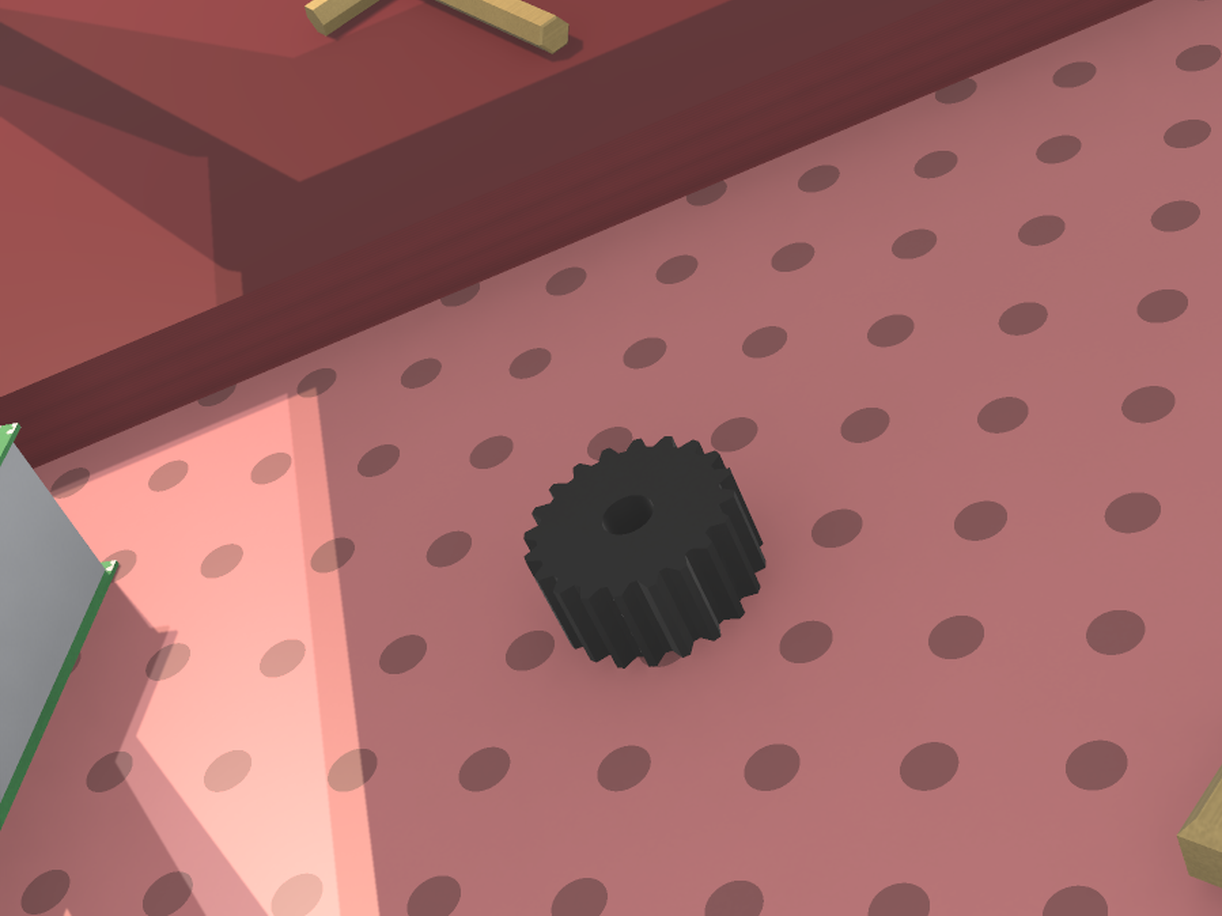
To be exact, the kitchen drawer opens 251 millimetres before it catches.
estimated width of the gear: 33 millimetres.
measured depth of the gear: 315 millimetres.
